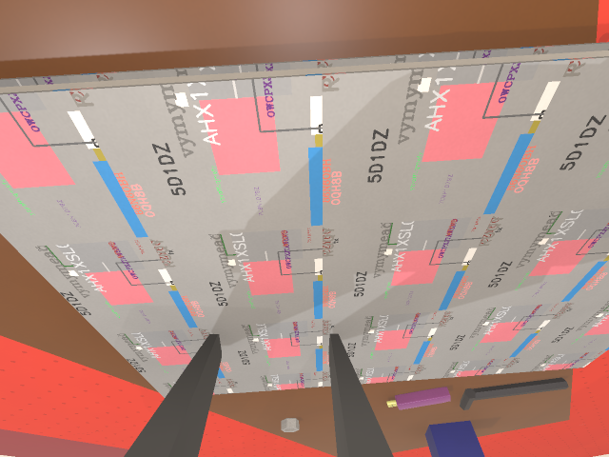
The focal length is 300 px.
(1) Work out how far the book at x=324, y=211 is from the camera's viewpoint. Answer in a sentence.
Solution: The depth of the book at x=324, y=211 is 83 millimeters.
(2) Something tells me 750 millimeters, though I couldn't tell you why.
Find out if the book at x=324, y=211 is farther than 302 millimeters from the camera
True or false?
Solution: False
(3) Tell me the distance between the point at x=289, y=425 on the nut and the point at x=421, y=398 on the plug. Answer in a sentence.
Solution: The segment joining the point at x=289, y=425 on the nut and the point at x=421, y=398 on the plug has a length of 105 millimeters.
